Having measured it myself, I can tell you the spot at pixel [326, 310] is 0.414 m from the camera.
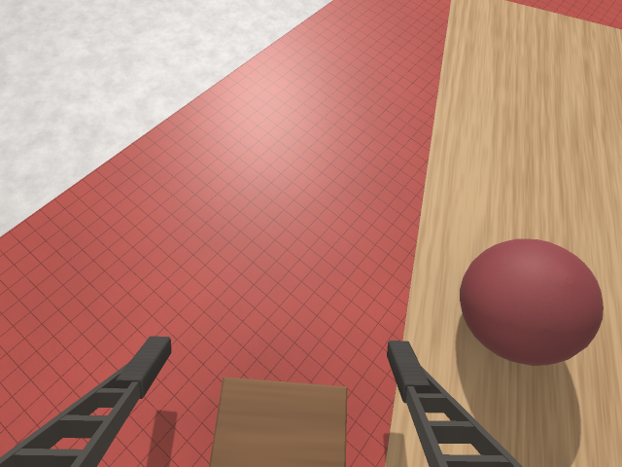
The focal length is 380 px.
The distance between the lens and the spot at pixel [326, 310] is 0.414 m.
